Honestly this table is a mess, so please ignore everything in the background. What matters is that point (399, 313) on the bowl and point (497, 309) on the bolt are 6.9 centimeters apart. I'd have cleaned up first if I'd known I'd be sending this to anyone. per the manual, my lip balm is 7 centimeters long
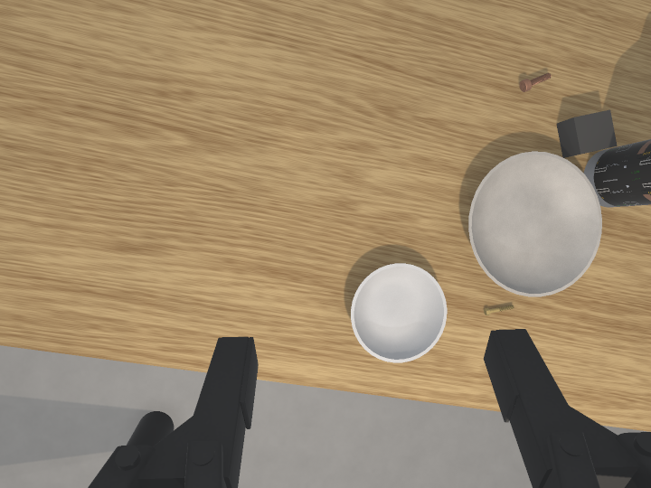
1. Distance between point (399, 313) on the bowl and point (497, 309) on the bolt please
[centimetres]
6.9 centimetres.
